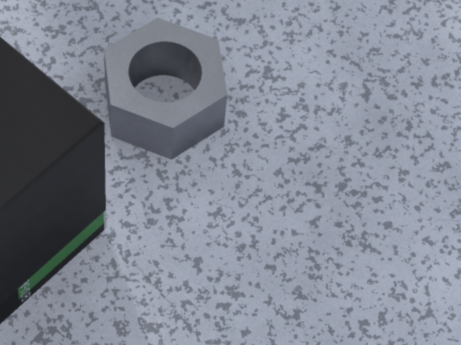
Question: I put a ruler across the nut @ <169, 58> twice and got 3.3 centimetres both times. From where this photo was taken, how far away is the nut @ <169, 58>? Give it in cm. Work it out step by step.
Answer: Actual span = 3.3 cm (as stated)
Edge pixels: (106, 95), (225, 82)
Apparent span = √((225 - 106)² + (95 - 82)²) = 120 px
Focal length ≈ 1600 px
Depth = focal length · actual span / apparent span = 1600 · 3.3 / 120 = 44.0 cm
